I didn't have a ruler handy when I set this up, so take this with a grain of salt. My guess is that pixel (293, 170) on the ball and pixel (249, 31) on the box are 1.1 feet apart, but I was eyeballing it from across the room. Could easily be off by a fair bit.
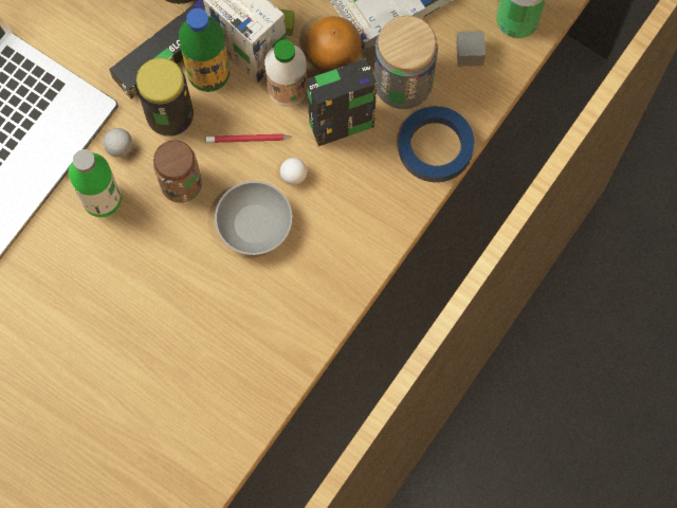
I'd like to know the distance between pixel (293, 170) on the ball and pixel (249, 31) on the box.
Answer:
0.7 feet
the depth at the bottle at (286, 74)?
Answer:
7.3 feet
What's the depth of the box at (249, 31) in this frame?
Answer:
7.3 feet
